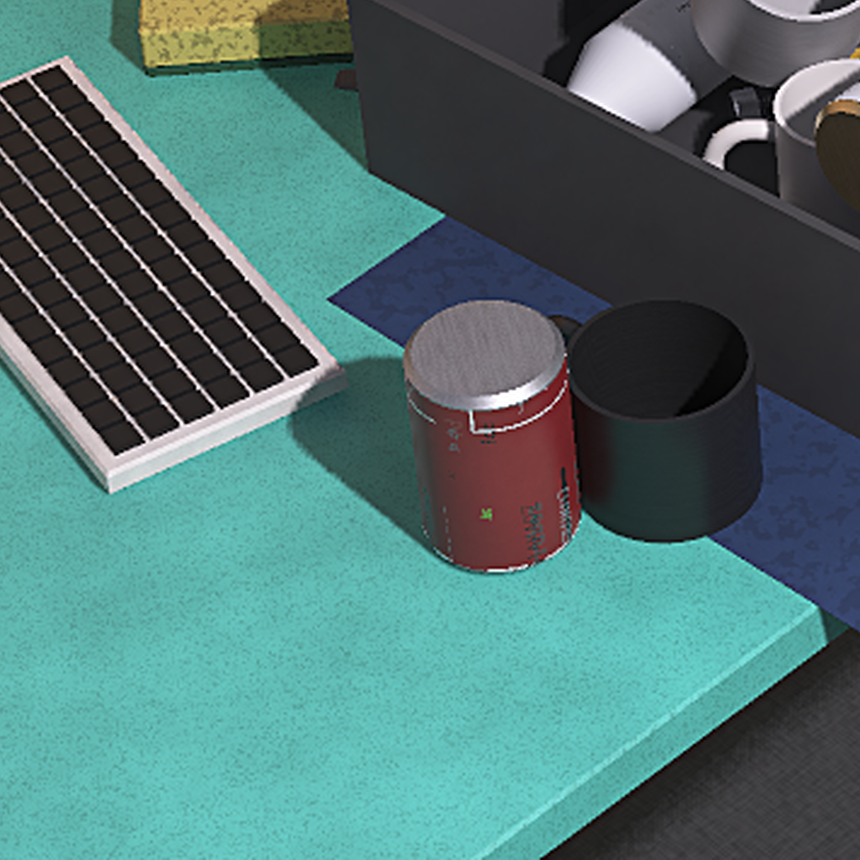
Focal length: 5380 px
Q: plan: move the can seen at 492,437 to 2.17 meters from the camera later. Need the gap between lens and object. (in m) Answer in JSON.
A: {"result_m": 2.43}
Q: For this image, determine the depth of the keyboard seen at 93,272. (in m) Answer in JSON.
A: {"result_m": 2.66}
